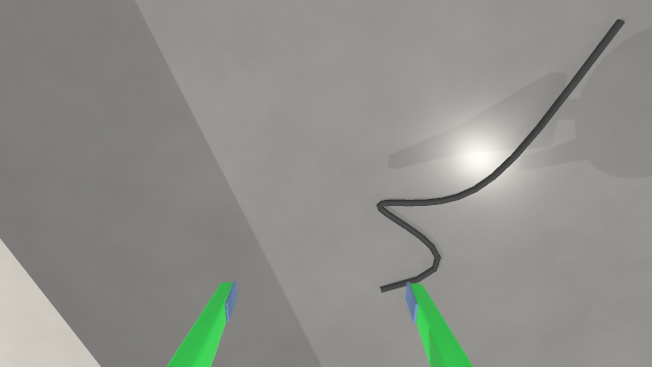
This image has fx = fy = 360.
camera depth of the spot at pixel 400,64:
213 millimeters
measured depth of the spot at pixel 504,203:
244 millimeters
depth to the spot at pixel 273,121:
224 millimeters
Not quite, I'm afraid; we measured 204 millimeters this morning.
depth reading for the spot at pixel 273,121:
204 millimeters
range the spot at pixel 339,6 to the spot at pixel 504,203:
152 millimeters
